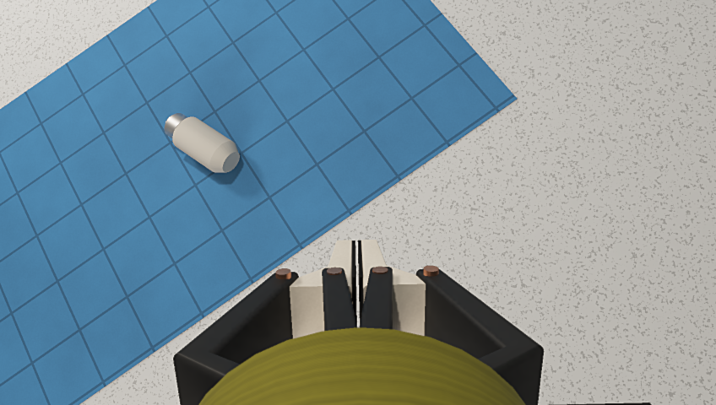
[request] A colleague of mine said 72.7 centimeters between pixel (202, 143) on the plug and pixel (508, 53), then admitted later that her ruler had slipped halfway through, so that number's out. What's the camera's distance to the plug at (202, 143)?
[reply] Maybe 27.1 centimeters.
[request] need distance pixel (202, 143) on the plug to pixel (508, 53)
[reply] Approximately 21.2 centimeters.
